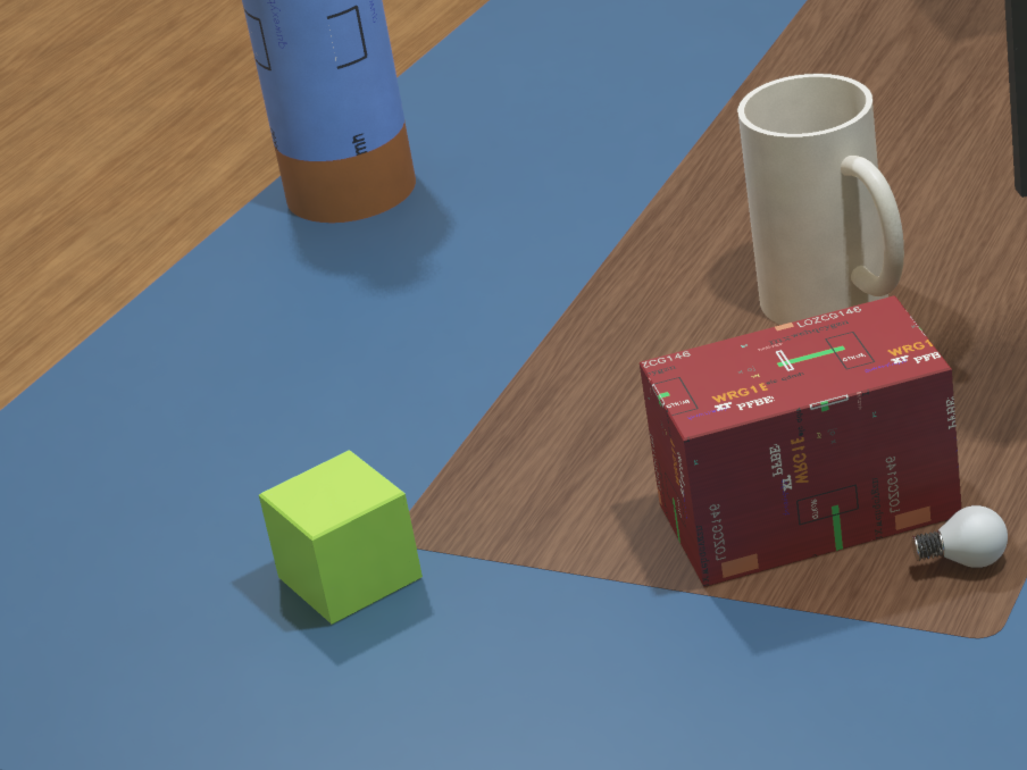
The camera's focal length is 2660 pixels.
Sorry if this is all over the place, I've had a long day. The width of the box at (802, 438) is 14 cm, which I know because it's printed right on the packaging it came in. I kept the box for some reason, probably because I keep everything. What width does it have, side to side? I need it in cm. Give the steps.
True size ≈ 14.0 cm (from the question)
No estimate is needed, so the answer is 14.0 cm.
